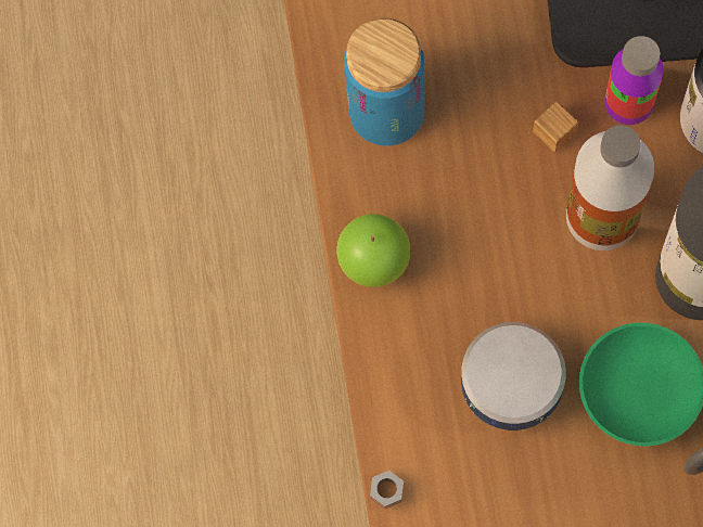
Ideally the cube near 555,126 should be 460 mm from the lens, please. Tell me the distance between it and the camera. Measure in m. 1.74 metres
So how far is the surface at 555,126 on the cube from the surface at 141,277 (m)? 0.84 metres
